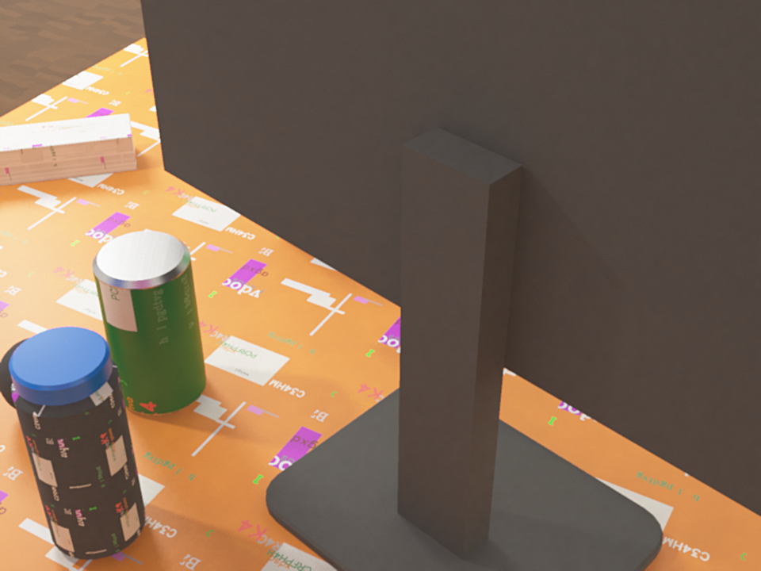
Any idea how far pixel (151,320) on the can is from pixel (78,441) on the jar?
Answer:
0.13 meters.
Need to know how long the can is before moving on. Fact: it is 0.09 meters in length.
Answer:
0.09 meters.
